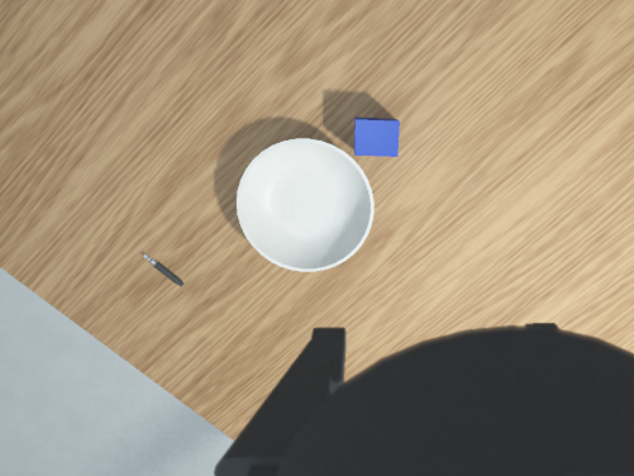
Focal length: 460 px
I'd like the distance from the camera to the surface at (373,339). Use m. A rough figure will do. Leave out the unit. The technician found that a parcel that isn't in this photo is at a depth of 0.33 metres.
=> 0.49
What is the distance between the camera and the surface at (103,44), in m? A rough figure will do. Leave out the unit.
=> 0.42
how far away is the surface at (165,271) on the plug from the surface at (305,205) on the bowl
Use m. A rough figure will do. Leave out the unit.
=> 0.16
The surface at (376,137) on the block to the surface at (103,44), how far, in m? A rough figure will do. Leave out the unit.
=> 0.25
